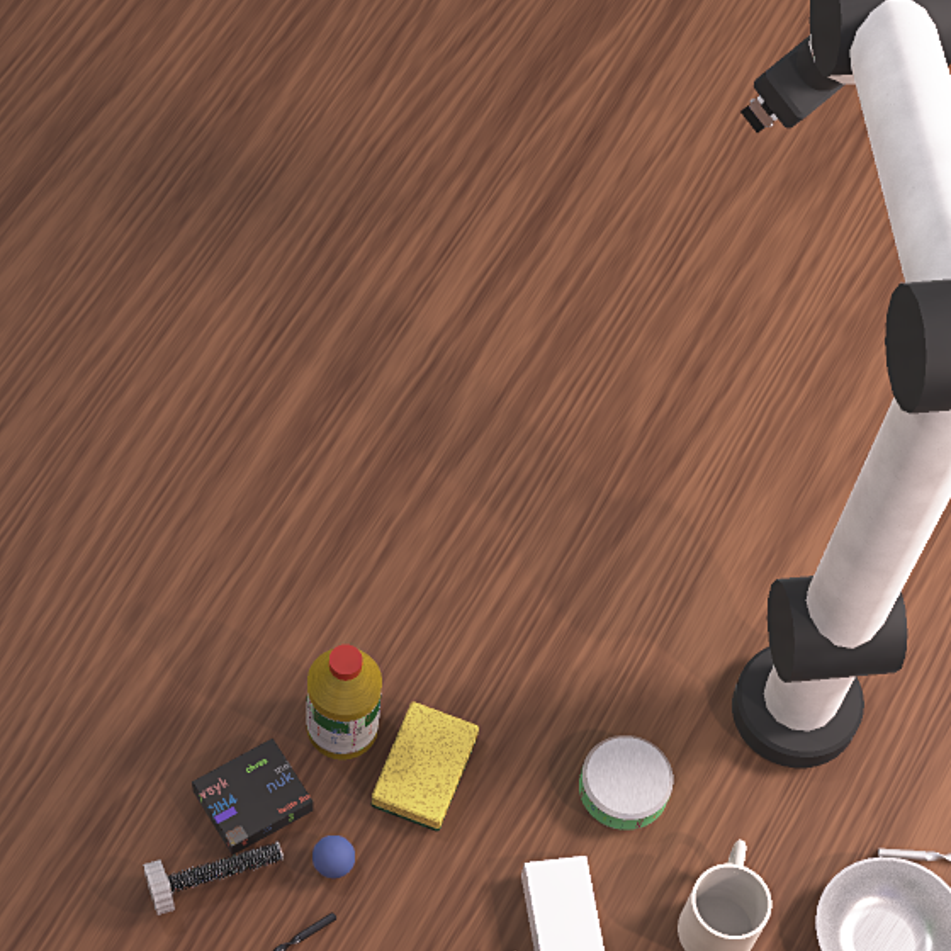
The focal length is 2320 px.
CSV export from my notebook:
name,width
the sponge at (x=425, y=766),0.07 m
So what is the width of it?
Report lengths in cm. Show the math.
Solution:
True size ≈ 7.0 cm (given)
Answer: 7.0 cm
